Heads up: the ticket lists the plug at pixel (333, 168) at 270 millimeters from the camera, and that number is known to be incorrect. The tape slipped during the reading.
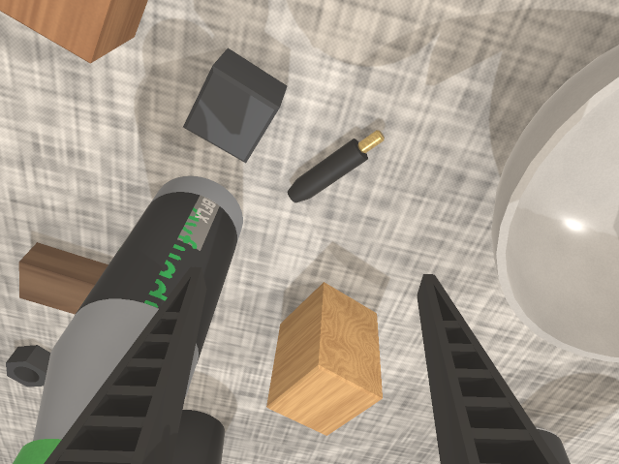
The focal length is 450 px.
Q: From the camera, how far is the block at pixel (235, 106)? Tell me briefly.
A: About 164 millimeters from the camera.
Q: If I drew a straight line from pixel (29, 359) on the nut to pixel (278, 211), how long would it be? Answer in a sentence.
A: They're about 200 millimeters apart.
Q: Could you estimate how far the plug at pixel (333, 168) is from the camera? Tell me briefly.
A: 194 millimeters or so.
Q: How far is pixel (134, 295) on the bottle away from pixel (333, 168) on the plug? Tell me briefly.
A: ~96 millimeters
